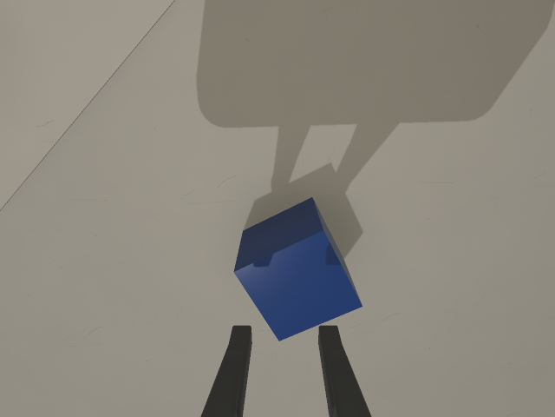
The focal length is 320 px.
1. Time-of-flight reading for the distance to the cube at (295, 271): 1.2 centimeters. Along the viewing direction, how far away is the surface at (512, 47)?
around 17.3 centimeters
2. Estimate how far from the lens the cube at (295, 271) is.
Roughly 16.3 centimeters. The 1.2 centimeters figure must have the wrong number or unit.
